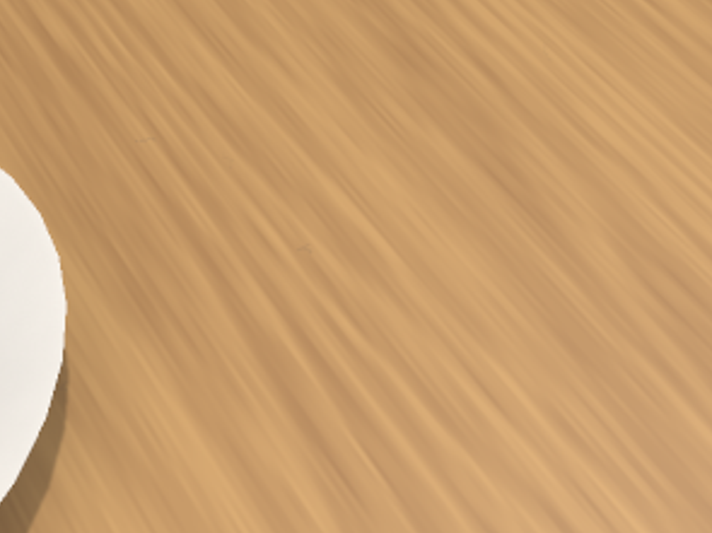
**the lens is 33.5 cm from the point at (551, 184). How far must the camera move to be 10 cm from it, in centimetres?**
23.5

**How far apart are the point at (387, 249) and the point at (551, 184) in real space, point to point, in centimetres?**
4.6

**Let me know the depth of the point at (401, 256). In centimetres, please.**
32.6

